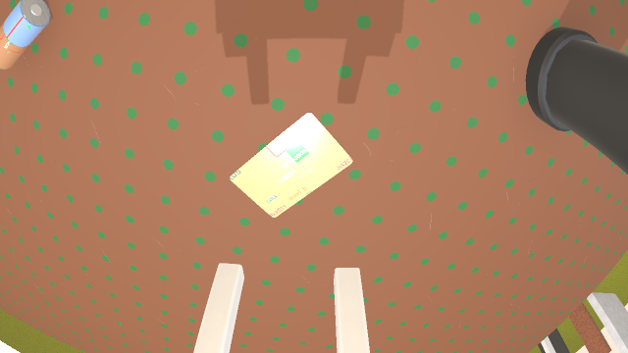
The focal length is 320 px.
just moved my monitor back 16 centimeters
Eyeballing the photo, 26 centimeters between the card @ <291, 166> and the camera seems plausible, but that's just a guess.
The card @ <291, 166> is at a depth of 25 centimeters.
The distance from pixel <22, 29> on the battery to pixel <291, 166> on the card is 25 centimeters.
